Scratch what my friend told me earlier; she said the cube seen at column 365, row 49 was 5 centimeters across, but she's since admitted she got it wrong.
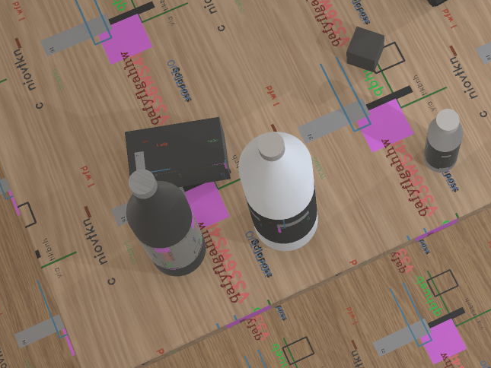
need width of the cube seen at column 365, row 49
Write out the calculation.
Depth ≈ 170.9 cm
Endpoints: (349, 44), (380, 54)
Span in pixels = √((380 − 349)² + (54 − 44)²) = 33 px
Focal length ≈ 1220 px
Real span = depth × span in pixels / focal length = 170.9 × 33 / 1220 = 4.6 cm
